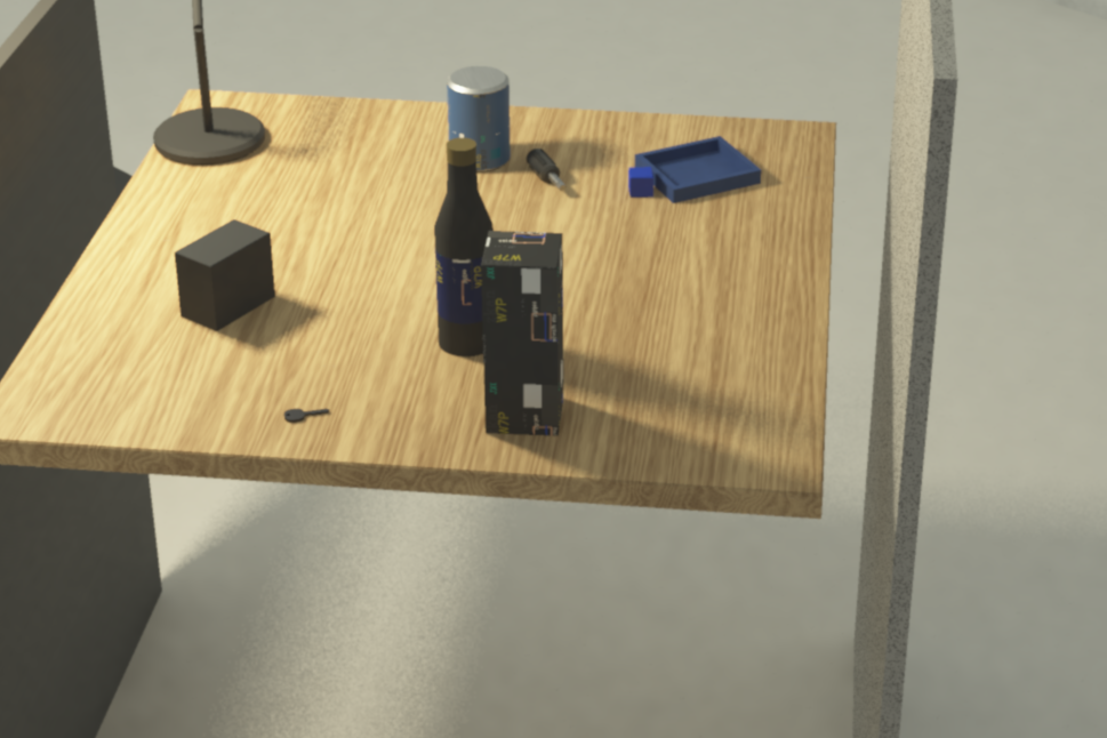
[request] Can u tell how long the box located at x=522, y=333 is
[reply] 0.2 m
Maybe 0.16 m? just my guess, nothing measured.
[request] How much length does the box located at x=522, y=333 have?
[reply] 0.2 m
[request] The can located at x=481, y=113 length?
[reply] 0.13 m
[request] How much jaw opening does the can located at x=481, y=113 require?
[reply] 0.07 m
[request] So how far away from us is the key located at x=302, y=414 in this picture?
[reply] 2.19 m
